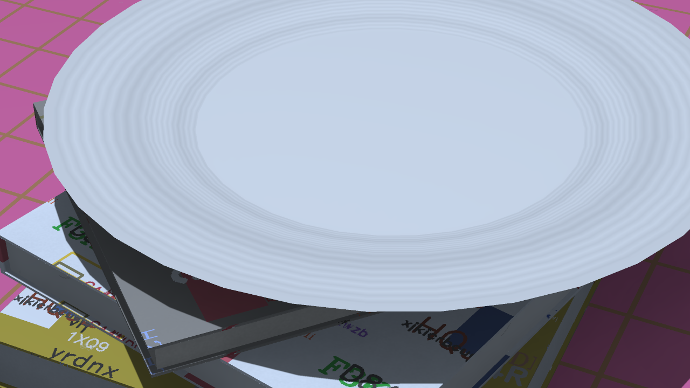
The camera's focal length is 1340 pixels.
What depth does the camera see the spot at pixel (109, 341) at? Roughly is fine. 39 centimeters.
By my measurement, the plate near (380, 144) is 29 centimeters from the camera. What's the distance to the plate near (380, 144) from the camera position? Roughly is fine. 29 centimeters.
